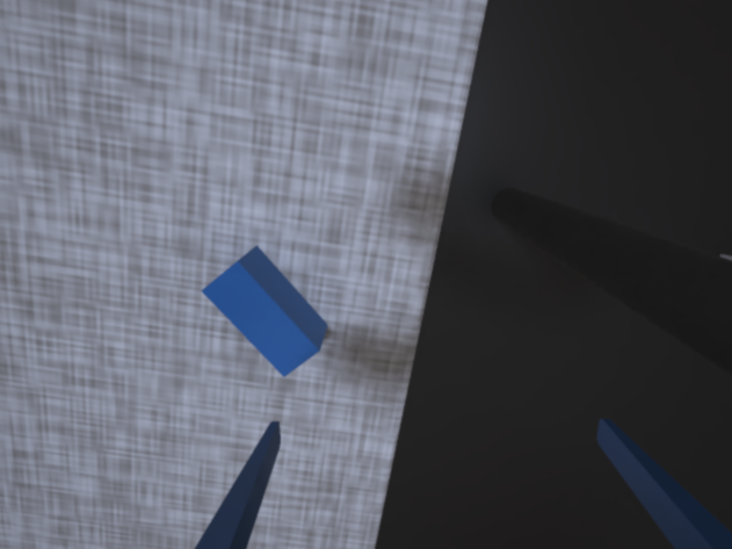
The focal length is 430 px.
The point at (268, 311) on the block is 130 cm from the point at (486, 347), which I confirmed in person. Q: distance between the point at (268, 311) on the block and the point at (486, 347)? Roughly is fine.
130 cm

